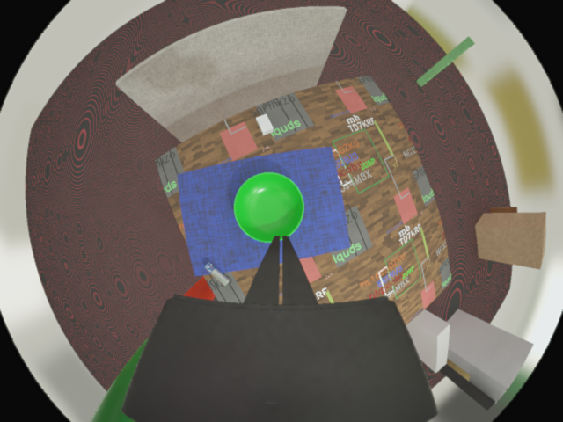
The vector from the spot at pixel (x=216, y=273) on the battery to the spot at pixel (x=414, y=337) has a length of 1.673m.
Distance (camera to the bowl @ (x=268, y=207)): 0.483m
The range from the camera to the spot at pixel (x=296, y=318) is 0.072m.
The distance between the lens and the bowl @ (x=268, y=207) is 0.483m.
